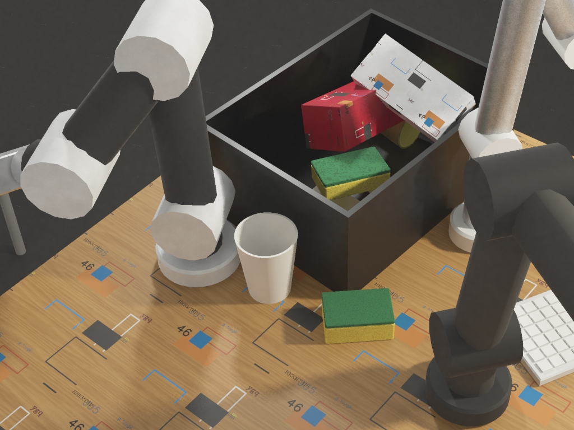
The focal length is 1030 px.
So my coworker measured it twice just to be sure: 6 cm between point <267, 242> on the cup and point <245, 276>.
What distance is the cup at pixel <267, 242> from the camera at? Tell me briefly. 144 cm from the camera.
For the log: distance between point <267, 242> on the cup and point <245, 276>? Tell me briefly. Straight line: 6 cm.
